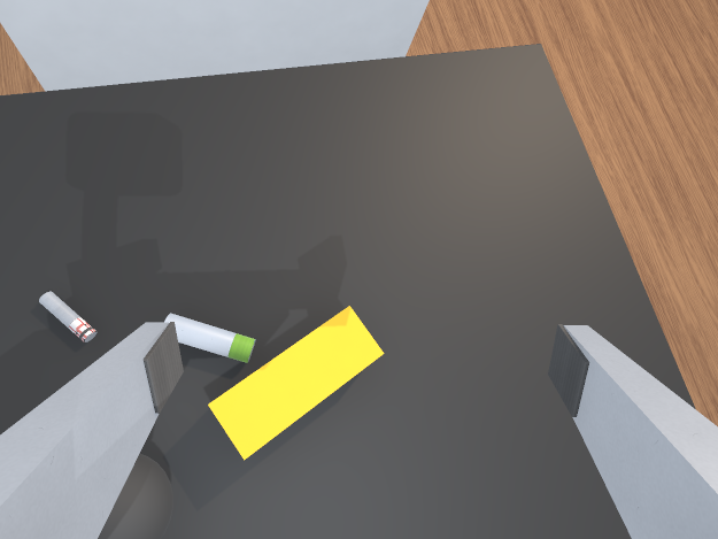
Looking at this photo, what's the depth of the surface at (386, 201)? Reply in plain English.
0.423 m or so.
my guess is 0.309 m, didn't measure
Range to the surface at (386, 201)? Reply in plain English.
That's 0.423 m.
